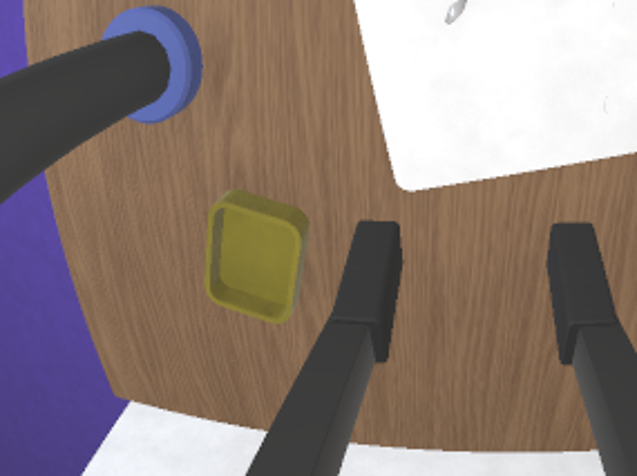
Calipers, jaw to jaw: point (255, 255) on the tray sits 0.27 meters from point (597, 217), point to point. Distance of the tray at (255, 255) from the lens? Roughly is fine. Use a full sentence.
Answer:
The distance from the camera to the tray at (255, 255) is 0.45 meters.
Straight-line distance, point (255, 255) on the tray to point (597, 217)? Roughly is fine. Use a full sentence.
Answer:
In the real scene, point (255, 255) on the tray and point (597, 217) are separated by 0.27 meters, point to point.
